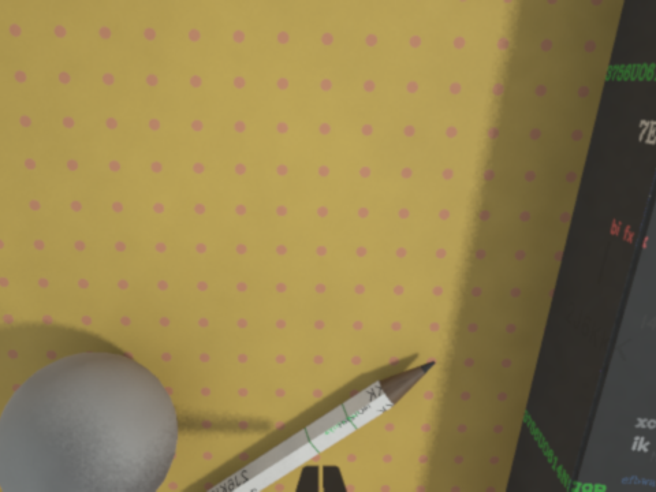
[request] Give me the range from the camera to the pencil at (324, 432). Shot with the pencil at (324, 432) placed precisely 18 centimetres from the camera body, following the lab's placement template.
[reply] 18 centimetres
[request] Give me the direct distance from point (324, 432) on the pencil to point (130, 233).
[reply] 8.5 centimetres
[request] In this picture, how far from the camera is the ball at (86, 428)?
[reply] 14.1 centimetres
